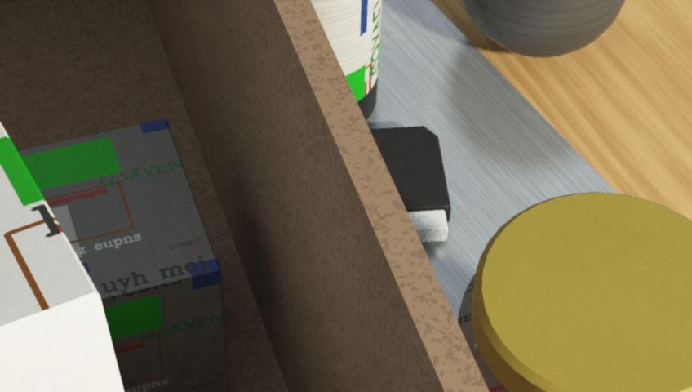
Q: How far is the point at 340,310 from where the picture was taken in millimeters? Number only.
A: 438
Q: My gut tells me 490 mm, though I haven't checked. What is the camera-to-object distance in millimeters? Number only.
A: 438
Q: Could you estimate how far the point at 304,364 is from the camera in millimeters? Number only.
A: 510
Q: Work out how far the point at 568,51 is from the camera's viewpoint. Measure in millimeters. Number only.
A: 638
